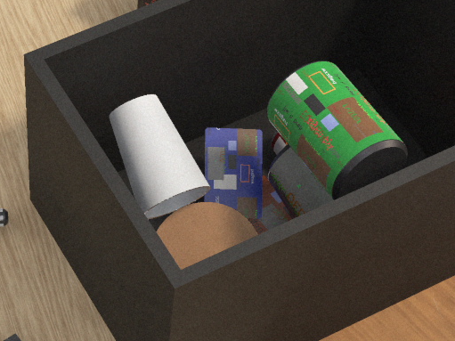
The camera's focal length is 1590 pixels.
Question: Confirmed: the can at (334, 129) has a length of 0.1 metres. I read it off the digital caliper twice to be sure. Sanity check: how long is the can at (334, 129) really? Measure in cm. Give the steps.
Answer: Physical size ~ 10.0 cm (your figure)
Answer: 10.0 cm
